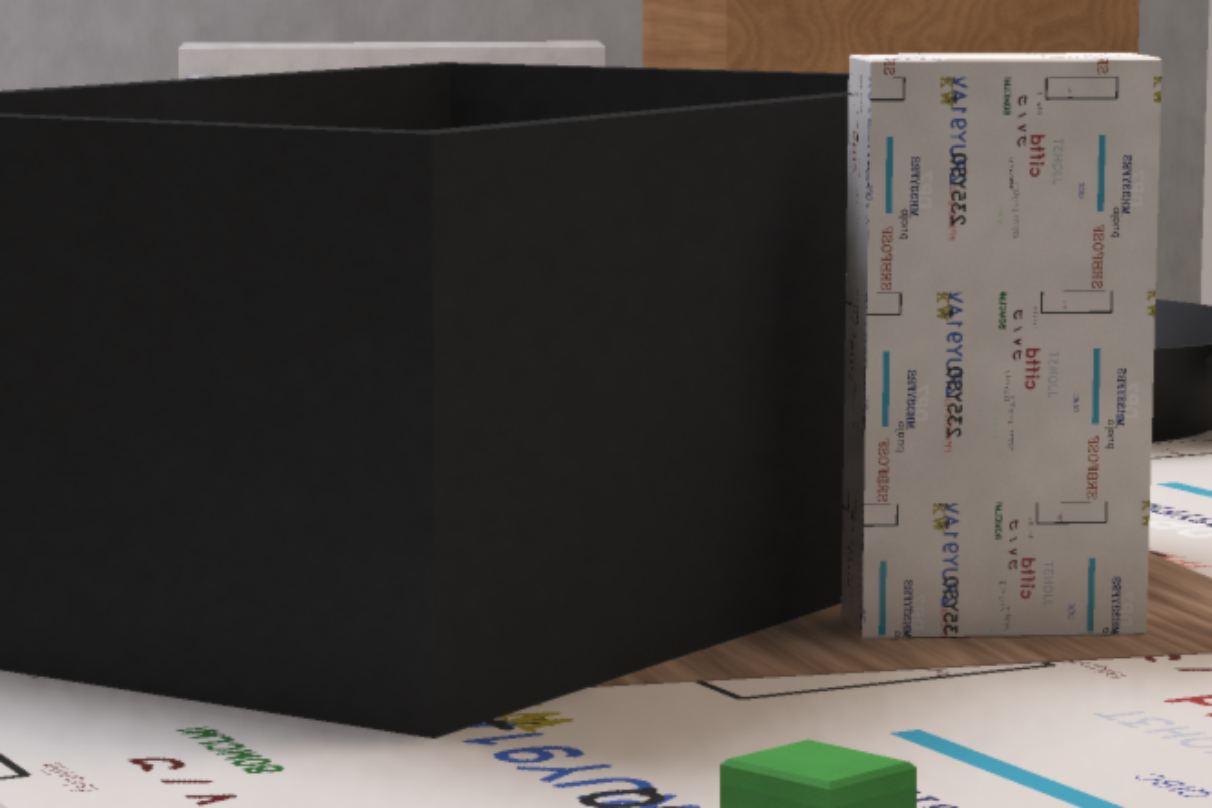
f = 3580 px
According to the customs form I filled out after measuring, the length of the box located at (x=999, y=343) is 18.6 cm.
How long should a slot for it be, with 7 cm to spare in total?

25.6 cm

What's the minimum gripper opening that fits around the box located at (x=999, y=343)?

approx. 9.7 cm

